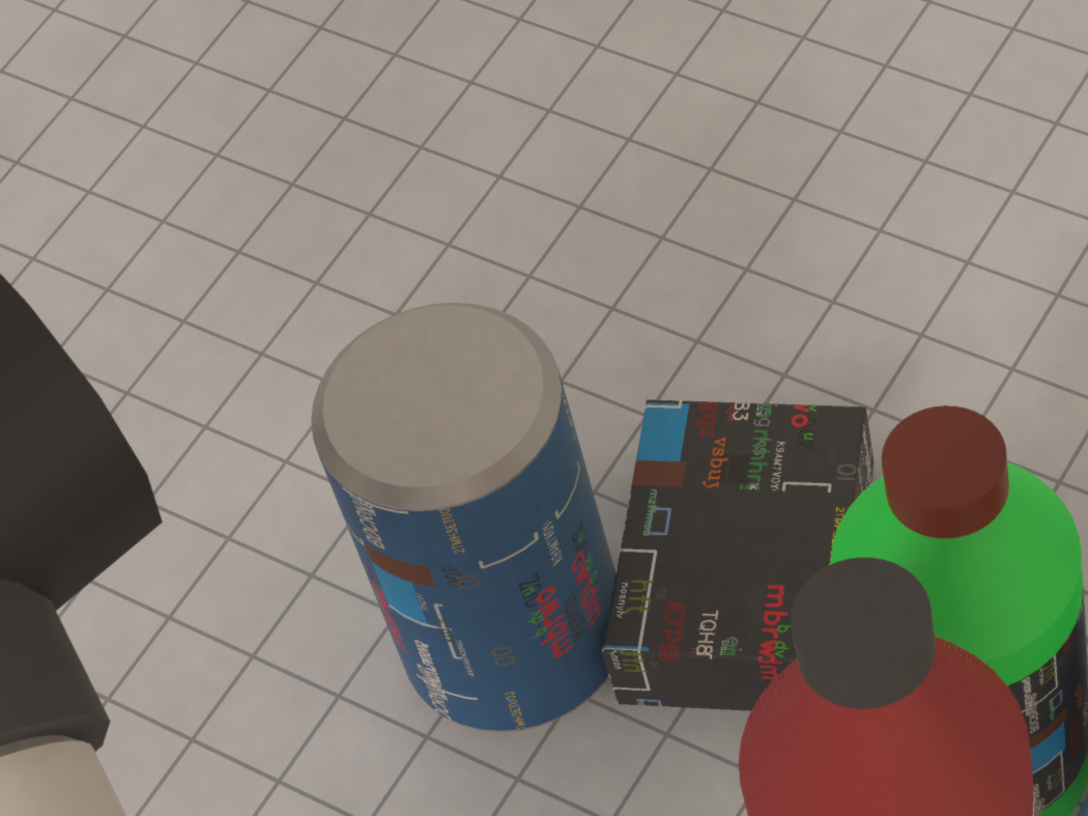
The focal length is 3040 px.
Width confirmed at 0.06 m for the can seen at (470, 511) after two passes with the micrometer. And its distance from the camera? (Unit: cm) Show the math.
True size = 6.0 cm (given)
Edge pixels: (362, 562), (586, 472)
Apparent size = √((586 − 362)² + (562 − 472)²) = 241 px
Depth = focal length × true size ÷ apparent size = 3040 × 6.0 ÷ 241 = 75.7 cm
